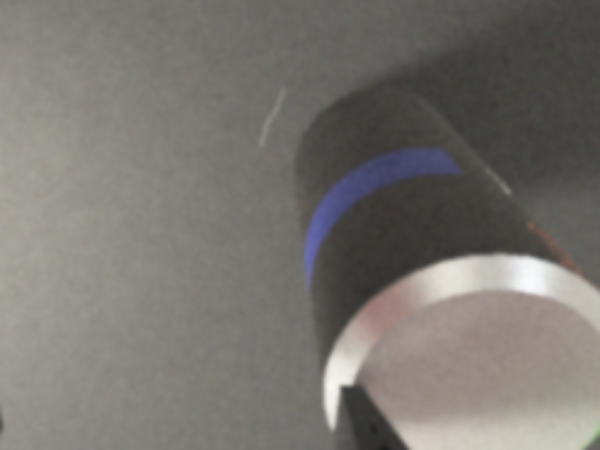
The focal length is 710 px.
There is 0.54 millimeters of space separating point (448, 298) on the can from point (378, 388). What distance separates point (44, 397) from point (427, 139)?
193 millimeters

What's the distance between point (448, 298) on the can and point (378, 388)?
0.54 millimeters can't be right. It looks like about 20 millimeters.

